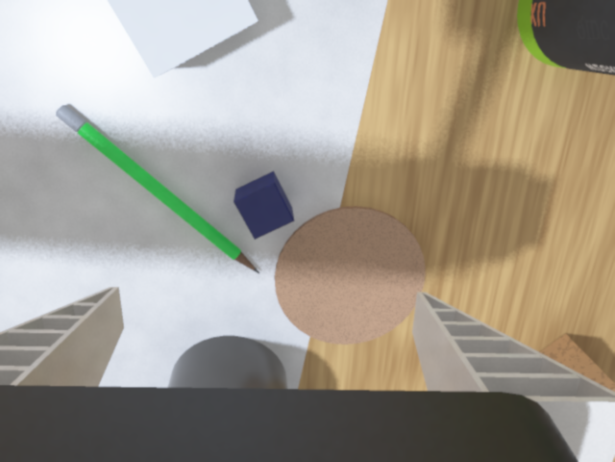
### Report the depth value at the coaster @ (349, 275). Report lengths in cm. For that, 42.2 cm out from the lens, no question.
42.2 cm

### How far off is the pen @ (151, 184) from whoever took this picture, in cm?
37.5 cm

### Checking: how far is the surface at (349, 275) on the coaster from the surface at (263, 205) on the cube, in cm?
10.4 cm

